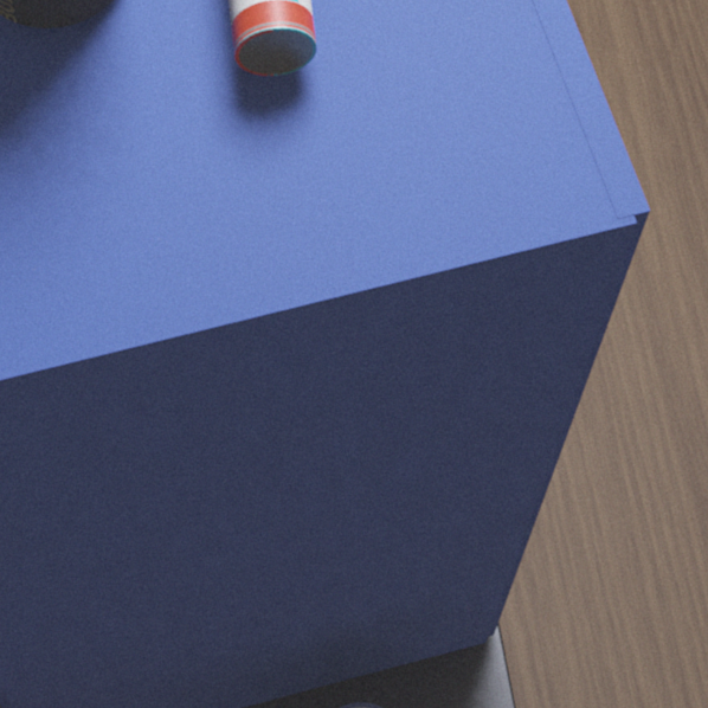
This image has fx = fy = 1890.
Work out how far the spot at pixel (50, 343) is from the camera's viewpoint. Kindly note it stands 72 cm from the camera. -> 72 cm.
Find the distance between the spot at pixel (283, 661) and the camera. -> 117.9 cm.
